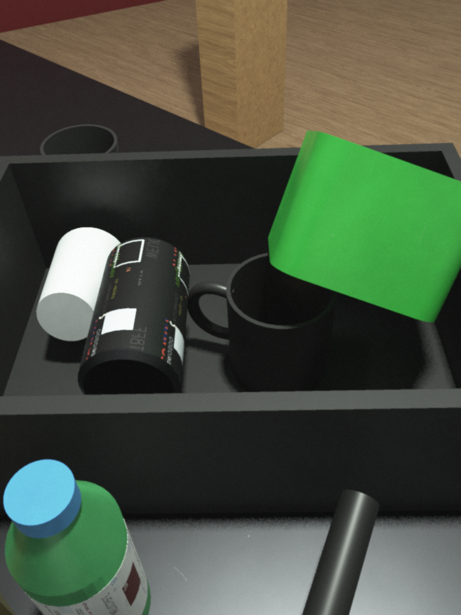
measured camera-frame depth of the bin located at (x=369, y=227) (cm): 35
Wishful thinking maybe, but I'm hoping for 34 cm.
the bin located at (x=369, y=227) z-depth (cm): 35
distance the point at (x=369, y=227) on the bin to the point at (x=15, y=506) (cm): 24
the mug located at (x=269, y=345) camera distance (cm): 40
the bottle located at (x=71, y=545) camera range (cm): 26
